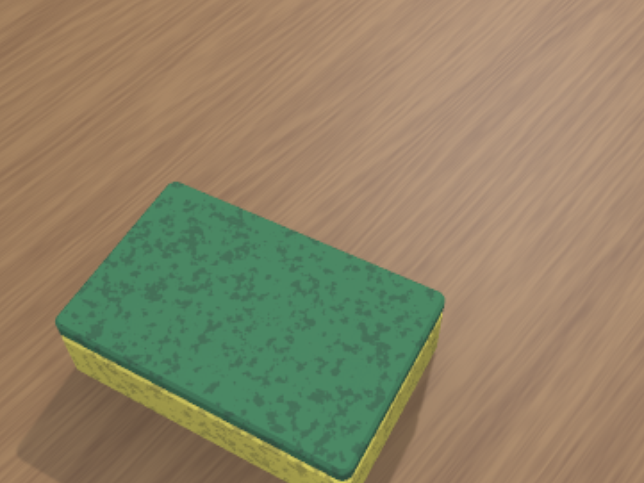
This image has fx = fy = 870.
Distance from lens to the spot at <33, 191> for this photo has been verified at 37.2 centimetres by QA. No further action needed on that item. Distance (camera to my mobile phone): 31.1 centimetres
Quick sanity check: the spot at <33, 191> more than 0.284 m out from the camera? Yes.
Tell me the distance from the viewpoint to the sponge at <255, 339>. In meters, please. 0.286
